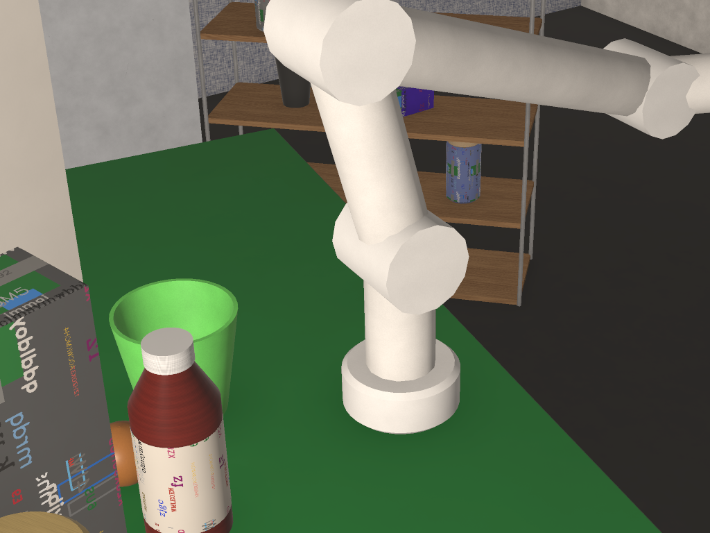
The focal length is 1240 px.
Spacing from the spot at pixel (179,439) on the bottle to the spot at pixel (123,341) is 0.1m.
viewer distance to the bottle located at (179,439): 0.542m.
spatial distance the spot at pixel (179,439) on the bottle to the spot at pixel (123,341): 0.1m.
